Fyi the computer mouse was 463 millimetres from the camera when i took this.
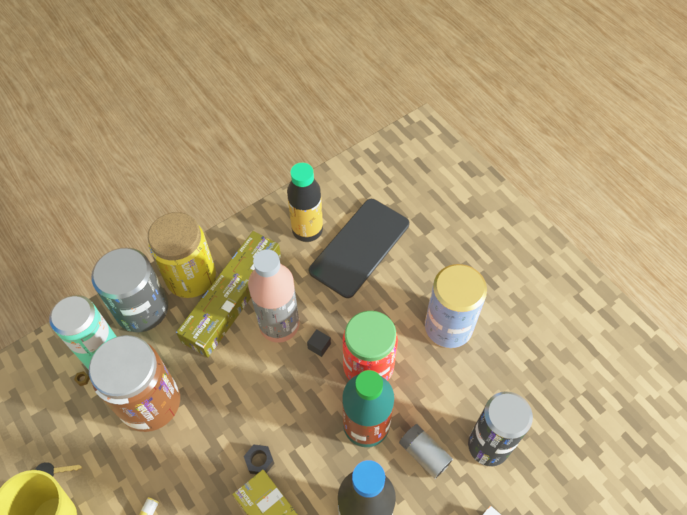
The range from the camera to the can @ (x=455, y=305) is 861 millimetres.
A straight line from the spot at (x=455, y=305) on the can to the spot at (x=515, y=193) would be 306 millimetres long.
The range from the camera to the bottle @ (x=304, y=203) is 963 millimetres.
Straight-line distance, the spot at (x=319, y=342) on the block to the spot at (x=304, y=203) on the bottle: 187 millimetres.
